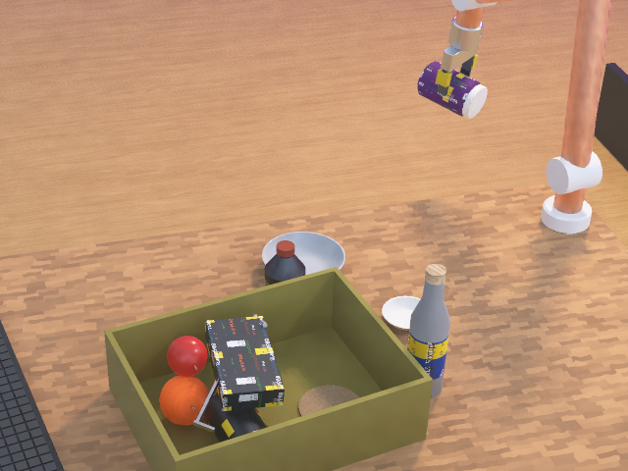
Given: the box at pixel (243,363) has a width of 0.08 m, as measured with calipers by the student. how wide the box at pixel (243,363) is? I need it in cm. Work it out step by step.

True size = 8.0 cm (given)
So the width is 8.0 cm.
